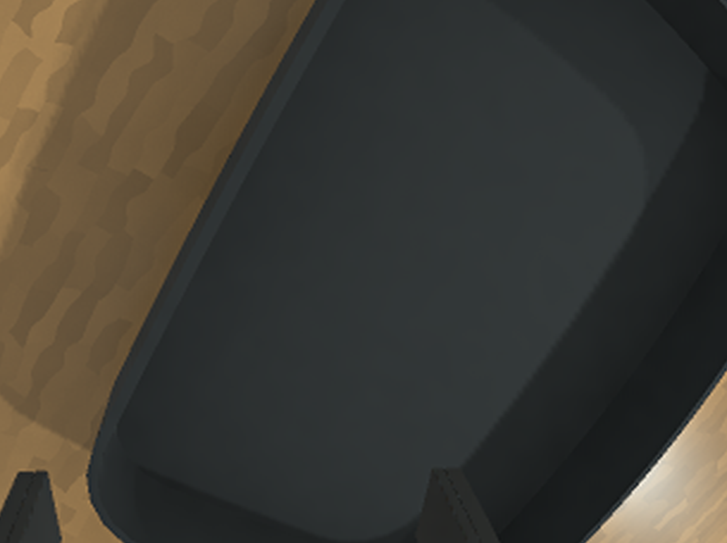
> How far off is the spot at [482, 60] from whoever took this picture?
20.8 centimetres.
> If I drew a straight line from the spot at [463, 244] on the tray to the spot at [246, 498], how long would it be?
14.3 centimetres.
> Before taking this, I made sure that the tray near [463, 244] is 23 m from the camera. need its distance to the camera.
It looks closer to 22.8 centimetres, so I'd double-check that 23 m.
